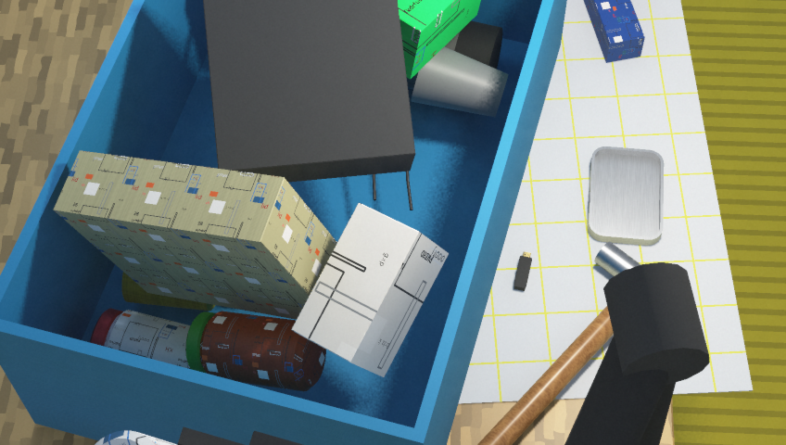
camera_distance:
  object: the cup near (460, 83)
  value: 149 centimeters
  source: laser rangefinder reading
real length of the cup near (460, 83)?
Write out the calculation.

Distance from the camera = 149.0 cm (your figure)
Edge pixels: (419, 71), (501, 95)
Span in pixels = √((501 − 419)² + (95 − 71)²) = 85 px
Focal length ≈ 1430 px
Real span = distance from the camera × span in pixels ÷ focal length = 149.0 × 85 ÷ 1430 = 8.9 cm
